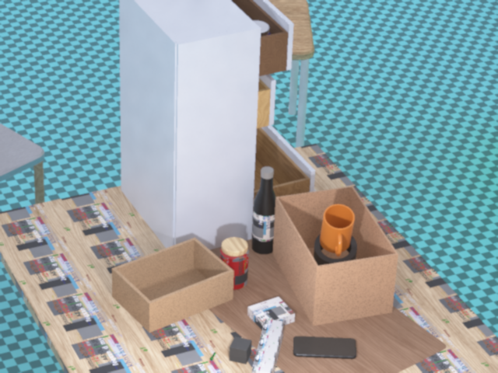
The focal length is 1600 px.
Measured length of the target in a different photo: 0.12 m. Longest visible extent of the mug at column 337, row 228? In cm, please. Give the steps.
Distance ≈ 380.4 cm
Edge pixels: (332, 252), (341, 204)
Size in pixels = √((341 − 332)² + (252 − 204)²) = 49 px
Actual size = distance × size in pixels ÷ focal length = 380.4 × 49 ÷ 1600 = 11.6 cm
